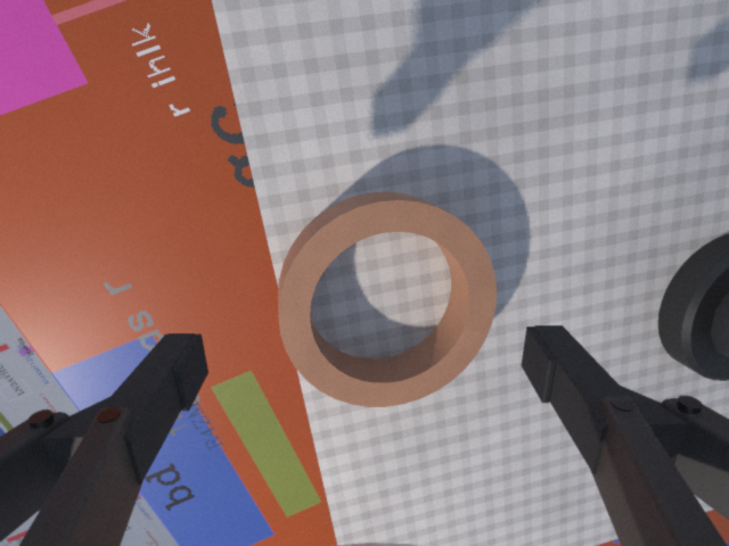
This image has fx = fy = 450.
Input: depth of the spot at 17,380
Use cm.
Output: 116 cm
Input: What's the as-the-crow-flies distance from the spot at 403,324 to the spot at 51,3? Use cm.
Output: 20 cm
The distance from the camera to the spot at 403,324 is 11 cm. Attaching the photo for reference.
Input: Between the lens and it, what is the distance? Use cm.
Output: 11 cm
